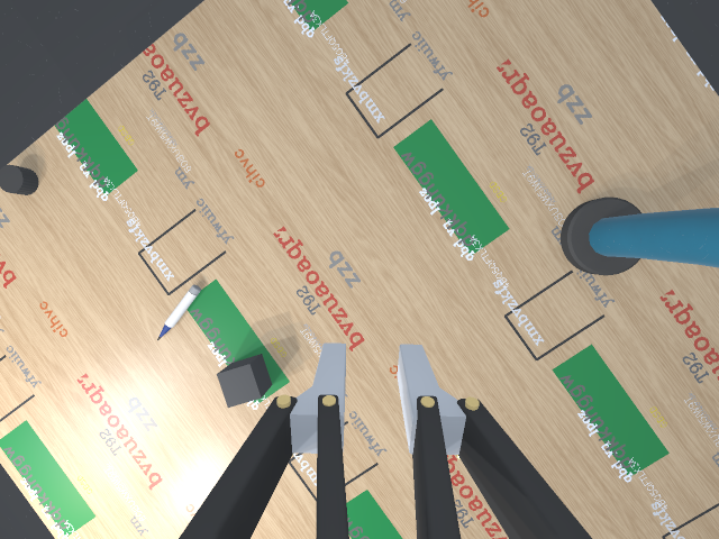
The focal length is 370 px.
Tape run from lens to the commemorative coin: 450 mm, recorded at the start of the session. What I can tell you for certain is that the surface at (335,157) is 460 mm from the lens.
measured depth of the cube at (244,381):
440 mm
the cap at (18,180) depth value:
468 mm
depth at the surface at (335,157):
460 mm
